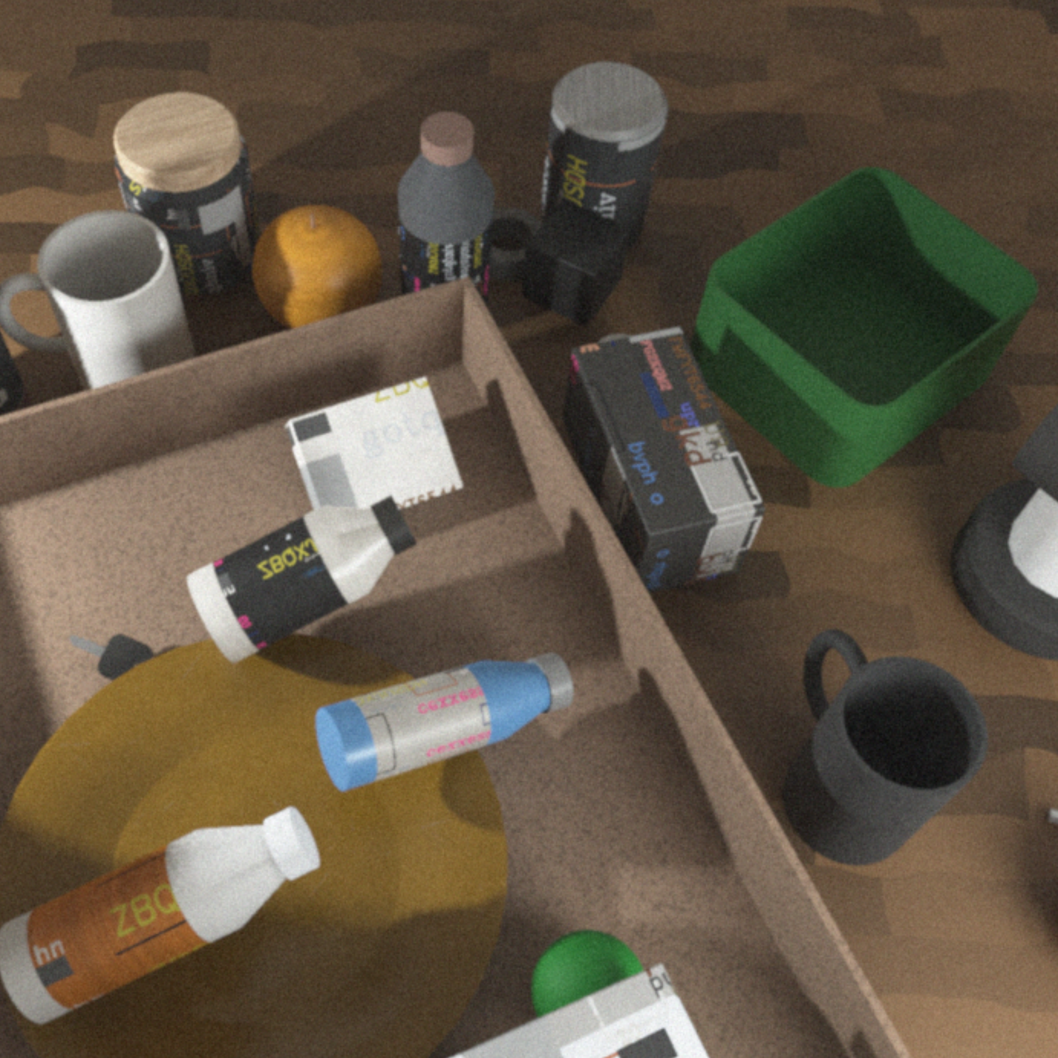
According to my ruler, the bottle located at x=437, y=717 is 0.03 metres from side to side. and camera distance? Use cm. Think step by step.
Physical size: about 3.0 cm (given)
Edge pixels: (434, 675), (457, 753)
Apparent size = sqrt((457 - 434)^2 + (753 - 675)^2) = 81 px
Focal length: about 1260 px
Distance from the camera = focal length * physical size / apparent size = 1260 * 3.0 / 81 = 46.7 cm
